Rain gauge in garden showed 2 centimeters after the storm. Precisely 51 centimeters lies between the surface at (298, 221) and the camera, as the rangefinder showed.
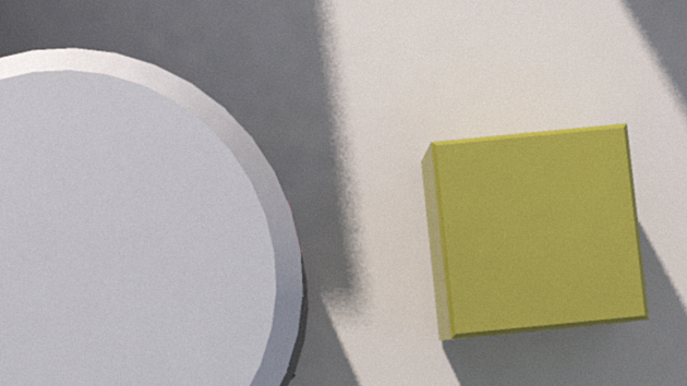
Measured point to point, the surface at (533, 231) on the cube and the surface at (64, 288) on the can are 14 centimeters apart.
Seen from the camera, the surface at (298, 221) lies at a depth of 51 centimeters.
